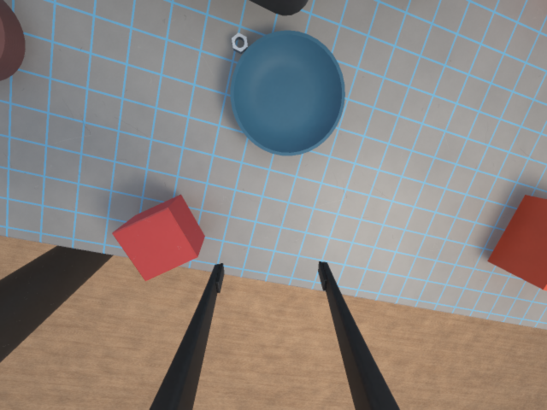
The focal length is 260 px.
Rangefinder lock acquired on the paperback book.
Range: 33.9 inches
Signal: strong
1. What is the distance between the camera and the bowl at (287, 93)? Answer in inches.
9.4
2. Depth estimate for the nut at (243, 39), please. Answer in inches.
8.8
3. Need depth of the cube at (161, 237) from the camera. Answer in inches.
8.4
